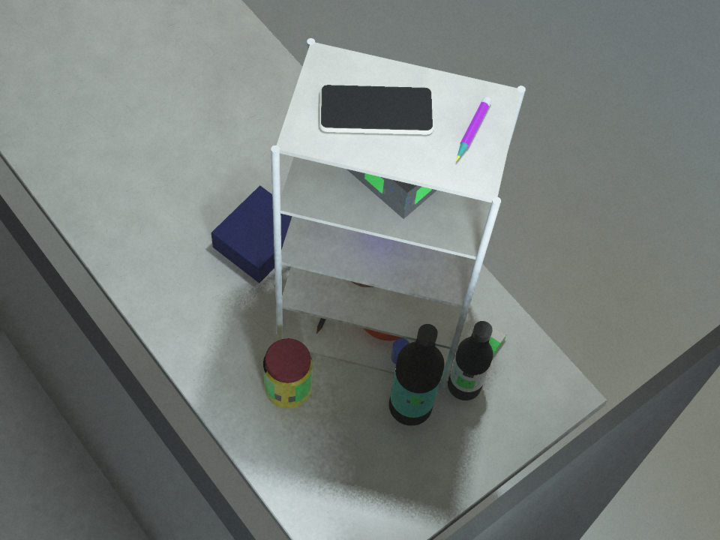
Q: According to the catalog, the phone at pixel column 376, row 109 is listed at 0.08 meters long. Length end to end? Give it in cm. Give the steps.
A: Actual size = 8.0 cm (as stated)
So the length is 8.0 cm.
